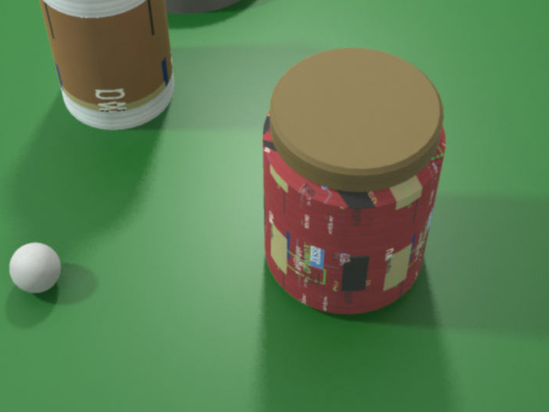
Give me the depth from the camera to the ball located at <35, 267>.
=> I'd estimate 0.495 m.
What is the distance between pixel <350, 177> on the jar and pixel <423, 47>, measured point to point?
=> Around 0.228 m.
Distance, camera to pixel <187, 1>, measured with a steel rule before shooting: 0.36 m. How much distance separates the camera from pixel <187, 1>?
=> 0.36 m.
